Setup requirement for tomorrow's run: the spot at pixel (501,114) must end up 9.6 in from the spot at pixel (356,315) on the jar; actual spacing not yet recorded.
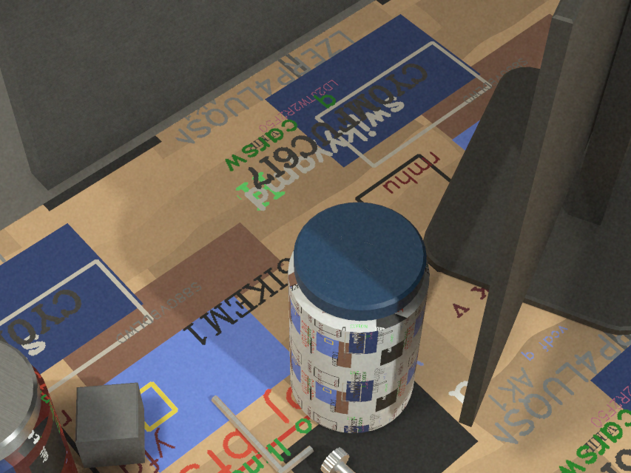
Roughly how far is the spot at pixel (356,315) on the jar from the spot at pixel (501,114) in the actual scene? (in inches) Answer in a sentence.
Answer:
It comes to 13 in.
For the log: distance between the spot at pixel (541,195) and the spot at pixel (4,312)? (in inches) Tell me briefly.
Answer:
About 16.5 in apart.
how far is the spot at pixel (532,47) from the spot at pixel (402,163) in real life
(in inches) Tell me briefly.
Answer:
6.8 in or so.
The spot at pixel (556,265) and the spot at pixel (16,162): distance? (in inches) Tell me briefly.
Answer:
Approximately 52.7 in.
